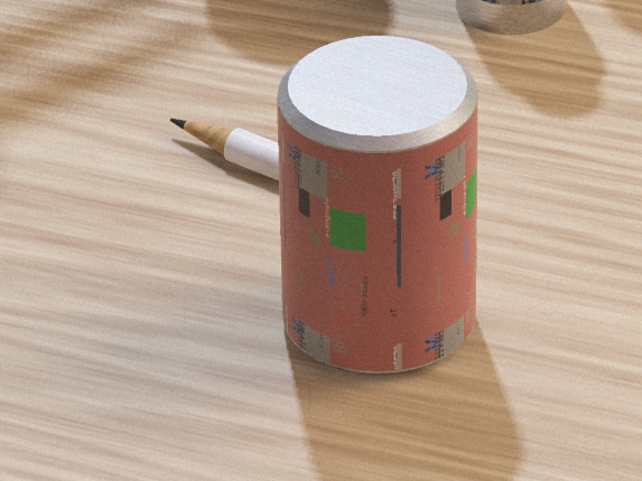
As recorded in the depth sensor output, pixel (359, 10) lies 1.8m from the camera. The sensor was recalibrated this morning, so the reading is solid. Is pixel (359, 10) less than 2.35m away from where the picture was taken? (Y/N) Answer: Y
